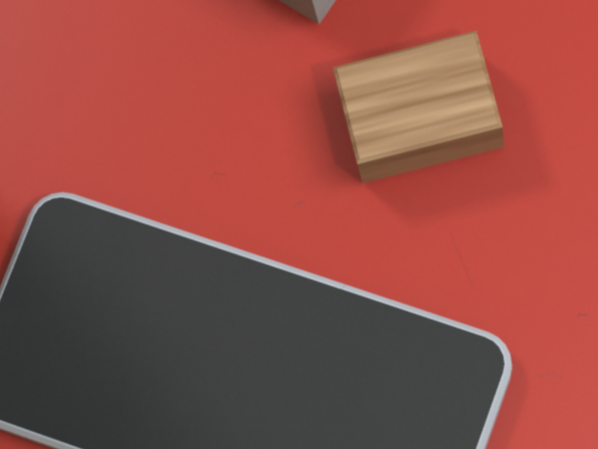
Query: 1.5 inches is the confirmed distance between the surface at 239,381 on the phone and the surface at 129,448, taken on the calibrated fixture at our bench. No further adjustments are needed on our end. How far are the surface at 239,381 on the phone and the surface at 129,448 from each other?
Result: 1.5 inches.
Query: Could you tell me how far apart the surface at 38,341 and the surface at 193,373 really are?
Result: 1.9 inches.
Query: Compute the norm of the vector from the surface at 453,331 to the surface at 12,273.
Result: 5.3 inches.
